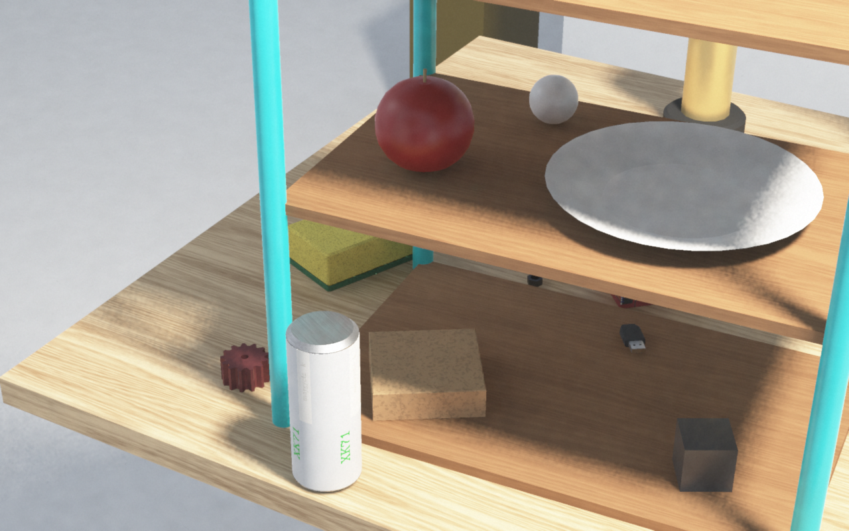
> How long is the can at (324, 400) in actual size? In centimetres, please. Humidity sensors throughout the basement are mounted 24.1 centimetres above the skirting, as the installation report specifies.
About 13.9 centimetres.
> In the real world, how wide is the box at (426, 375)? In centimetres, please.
About 9 centimetres.
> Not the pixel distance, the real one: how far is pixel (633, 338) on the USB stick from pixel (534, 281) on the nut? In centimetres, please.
About 13.4 centimetres.
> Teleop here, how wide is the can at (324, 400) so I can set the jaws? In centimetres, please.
About 5.2 centimetres.
